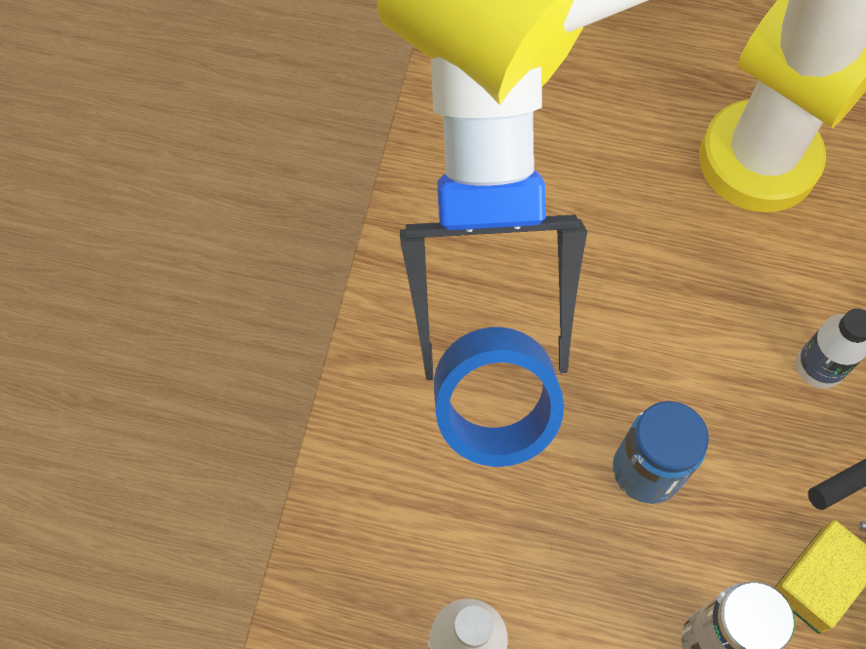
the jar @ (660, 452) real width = 6.9cm
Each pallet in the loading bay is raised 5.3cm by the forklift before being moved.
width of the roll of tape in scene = 9.5cm
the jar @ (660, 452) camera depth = 102.8cm
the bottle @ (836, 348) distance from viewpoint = 110.2cm
